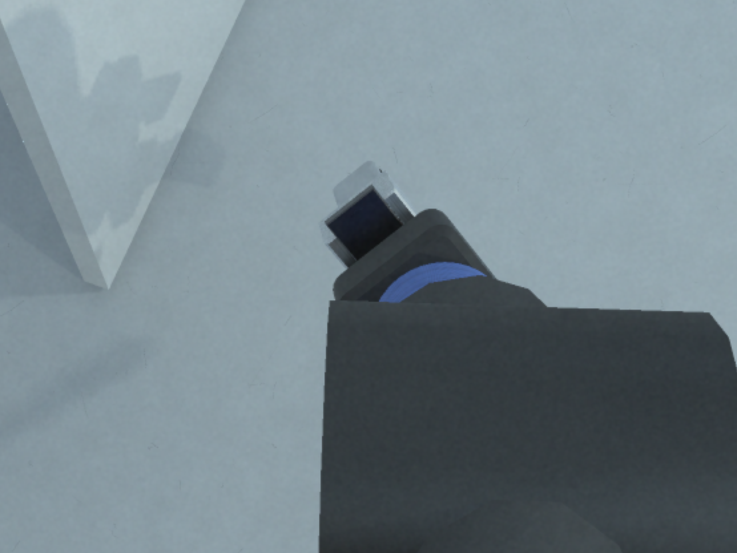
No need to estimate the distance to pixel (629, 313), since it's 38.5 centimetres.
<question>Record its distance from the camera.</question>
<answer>38.5 centimetres</answer>
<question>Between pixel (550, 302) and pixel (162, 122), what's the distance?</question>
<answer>23.1 centimetres</answer>
